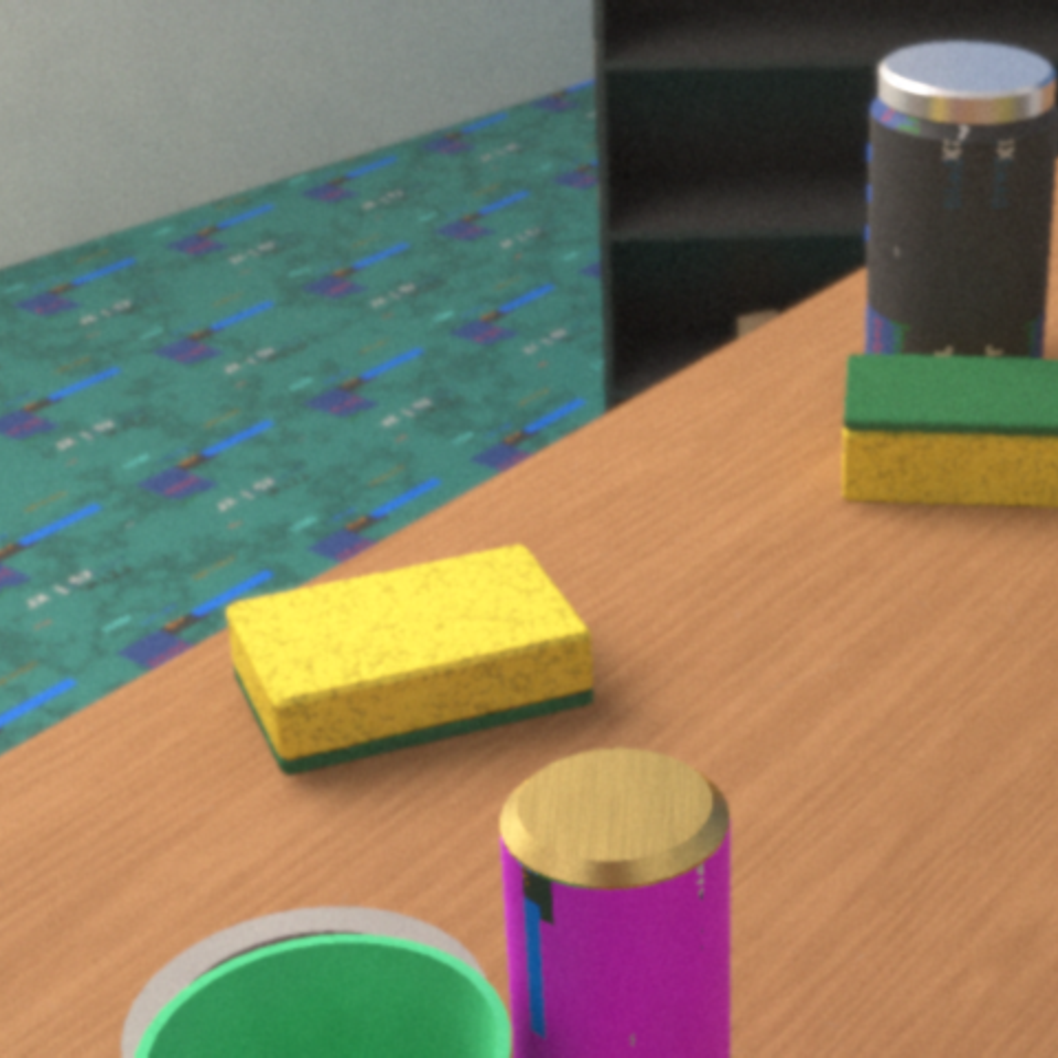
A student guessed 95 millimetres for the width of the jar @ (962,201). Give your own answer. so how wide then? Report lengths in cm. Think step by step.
Distance from the camera ≈ 101.0 cm
Opposite edges: (868, 196), (1051, 202)
Size in pixels = √((1051 - 868)² + (202 - 196)²) = 183 px
Focal length ≈ 2330 px
Physical size = distance from the camera · size in pixels / focal length = 101.0 · 183 / 2330 = 7.9 cm
